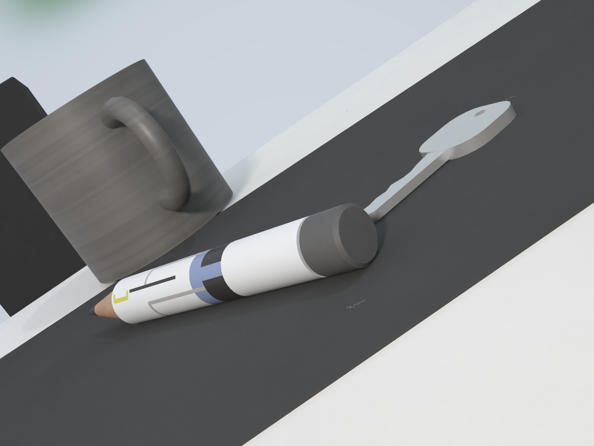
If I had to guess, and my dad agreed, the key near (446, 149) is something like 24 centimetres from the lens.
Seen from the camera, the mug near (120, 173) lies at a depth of 31 centimetres.
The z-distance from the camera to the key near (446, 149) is 20 centimetres.
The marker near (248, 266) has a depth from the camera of 18 centimetres.
